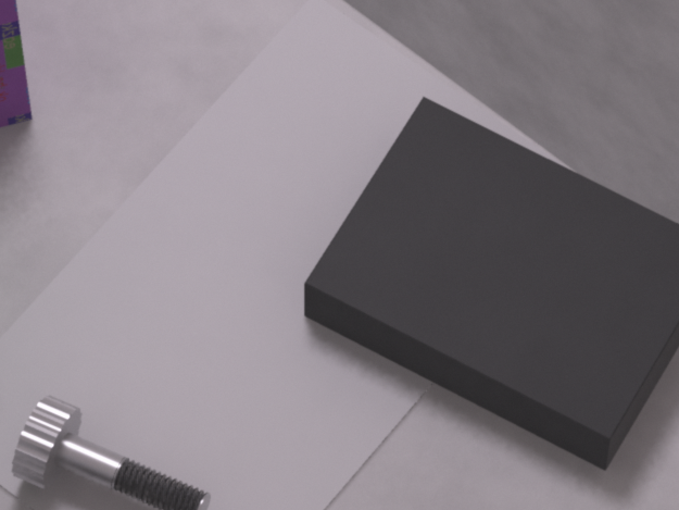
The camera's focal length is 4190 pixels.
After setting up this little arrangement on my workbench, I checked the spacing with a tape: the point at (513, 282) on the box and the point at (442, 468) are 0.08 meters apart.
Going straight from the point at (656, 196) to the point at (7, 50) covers 0.59 meters.
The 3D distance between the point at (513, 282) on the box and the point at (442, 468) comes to 0.08 meters.
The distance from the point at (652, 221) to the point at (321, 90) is 0.16 meters.
